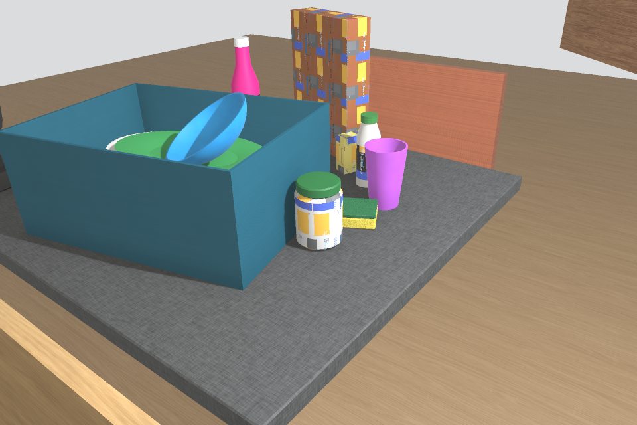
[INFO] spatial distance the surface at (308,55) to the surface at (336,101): 122 mm.
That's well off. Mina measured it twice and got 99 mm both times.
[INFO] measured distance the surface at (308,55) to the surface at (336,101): 99 mm.
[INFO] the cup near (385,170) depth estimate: 684 mm.
